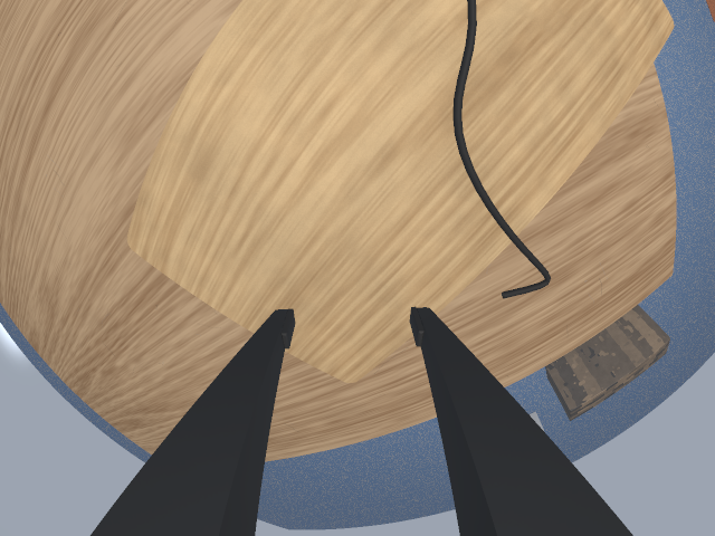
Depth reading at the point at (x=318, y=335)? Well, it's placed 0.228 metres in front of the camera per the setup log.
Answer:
0.228 metres
